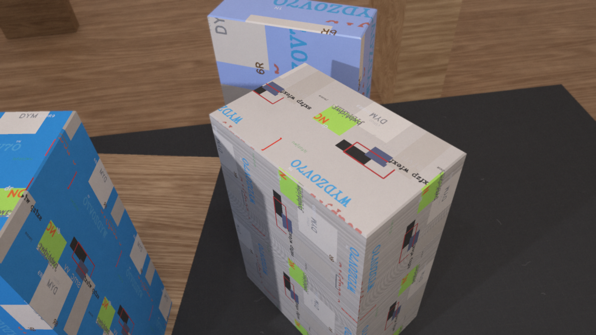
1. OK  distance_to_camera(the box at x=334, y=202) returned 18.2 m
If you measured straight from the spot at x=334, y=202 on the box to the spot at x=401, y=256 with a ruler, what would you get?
5.4 centimeters.
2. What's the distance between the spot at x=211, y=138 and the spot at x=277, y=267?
21.4 centimeters.
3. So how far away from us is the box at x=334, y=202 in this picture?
18.2 m can't be right. It looks like about 18.2 centimeters.
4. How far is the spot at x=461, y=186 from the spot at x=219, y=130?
24.8 centimeters.
